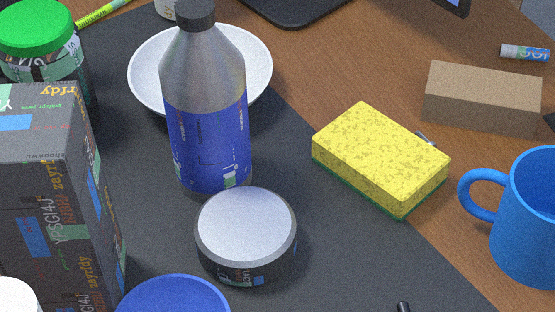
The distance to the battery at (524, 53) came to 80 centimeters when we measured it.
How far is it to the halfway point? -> 40 centimeters
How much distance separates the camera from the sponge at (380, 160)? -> 67.2 centimeters
